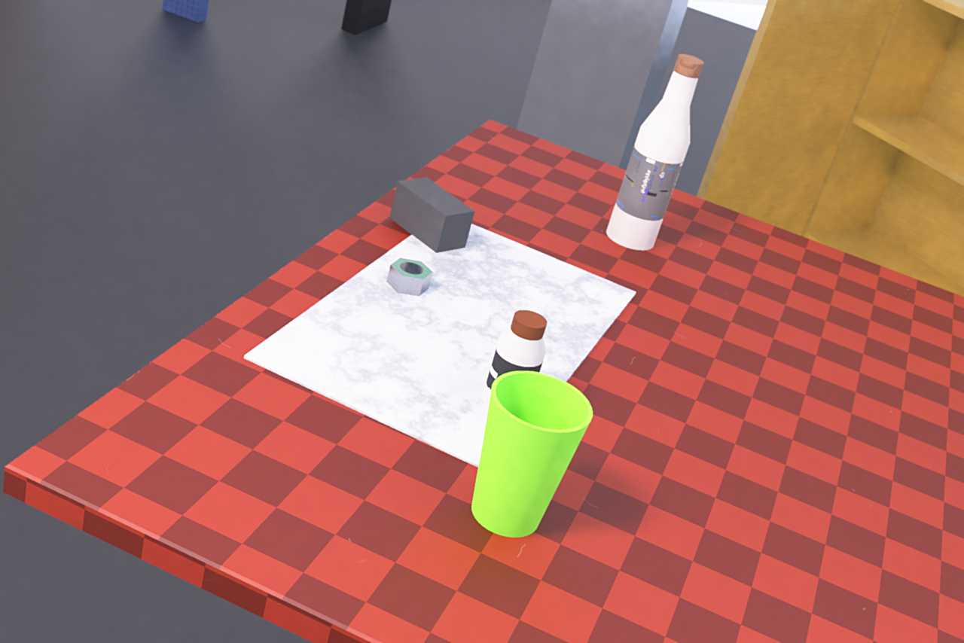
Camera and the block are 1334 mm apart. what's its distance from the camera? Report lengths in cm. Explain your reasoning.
Distance from the camera: about 133.4 cm (as stated)
So the depth is 133.4 cm.
